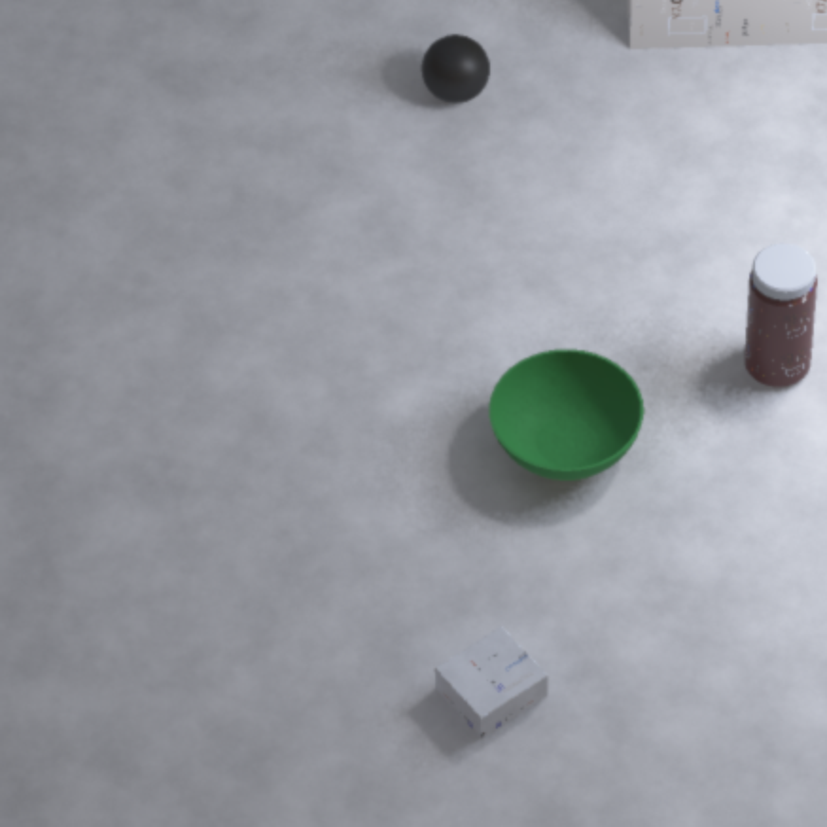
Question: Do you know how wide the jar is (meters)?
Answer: 0.06 metres

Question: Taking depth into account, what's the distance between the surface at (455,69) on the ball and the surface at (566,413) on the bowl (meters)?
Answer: 0.4 metres

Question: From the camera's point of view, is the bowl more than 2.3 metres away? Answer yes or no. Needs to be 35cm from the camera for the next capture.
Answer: yes

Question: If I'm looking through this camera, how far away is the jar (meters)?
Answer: 3.65 metres

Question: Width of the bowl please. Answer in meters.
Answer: 0.14 metres

